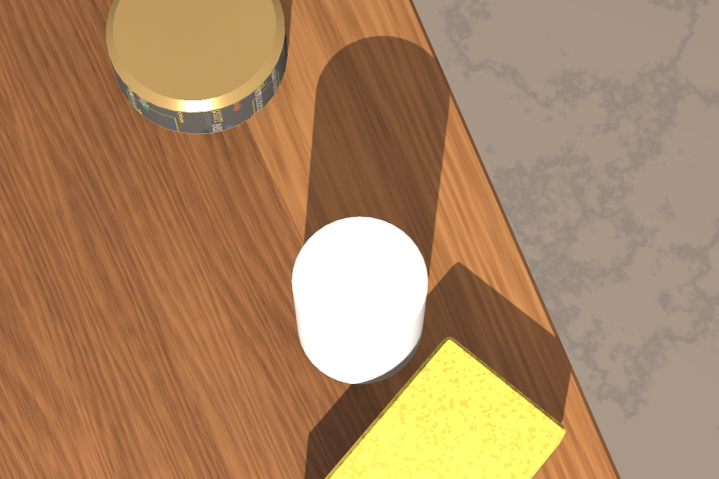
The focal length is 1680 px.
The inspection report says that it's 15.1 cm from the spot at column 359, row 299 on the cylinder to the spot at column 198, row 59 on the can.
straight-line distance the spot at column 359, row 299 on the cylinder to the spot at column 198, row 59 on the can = 15.1 cm
